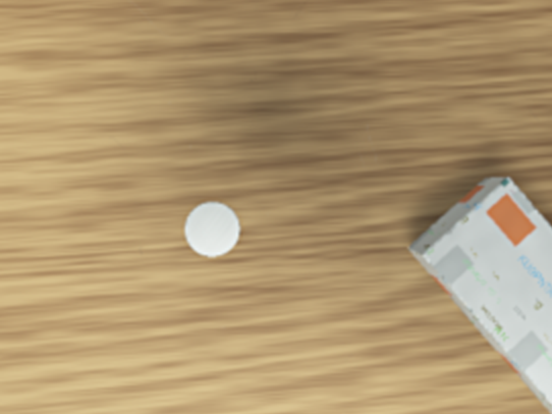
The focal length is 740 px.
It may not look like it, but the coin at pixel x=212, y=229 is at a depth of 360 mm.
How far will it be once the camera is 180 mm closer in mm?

180 mm.

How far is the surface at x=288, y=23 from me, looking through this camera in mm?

359 mm.

